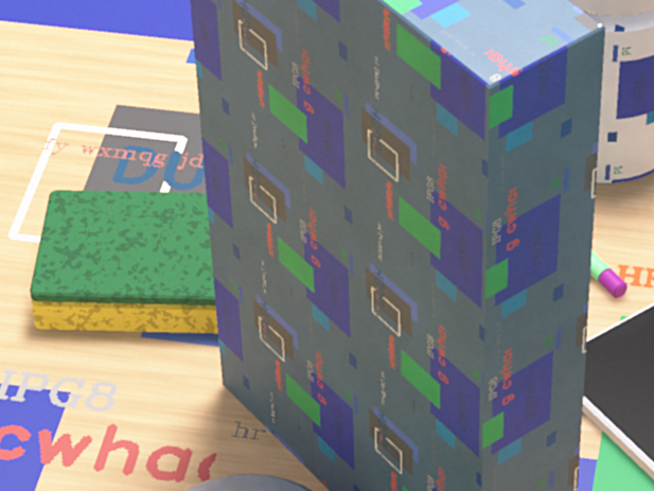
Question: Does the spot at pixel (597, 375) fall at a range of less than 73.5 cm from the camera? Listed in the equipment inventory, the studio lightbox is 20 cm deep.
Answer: no

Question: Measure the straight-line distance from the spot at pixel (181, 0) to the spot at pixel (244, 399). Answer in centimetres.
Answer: about 28.8 cm

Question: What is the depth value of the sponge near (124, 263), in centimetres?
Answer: about 114.4 cm

